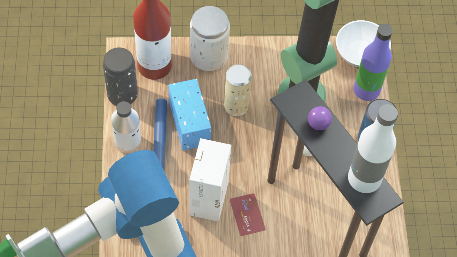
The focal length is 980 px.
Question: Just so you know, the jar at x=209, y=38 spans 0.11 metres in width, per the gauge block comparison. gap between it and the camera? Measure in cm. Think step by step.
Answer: True span ≈ 11.0 cm, as given
Edges: (190, 38), (229, 38)
Span in the image = 229 - 190 = 39 px
Distance from the camera = focal length × true span / span in the image = 980 × 11.0 / 39 = 276.4 cm
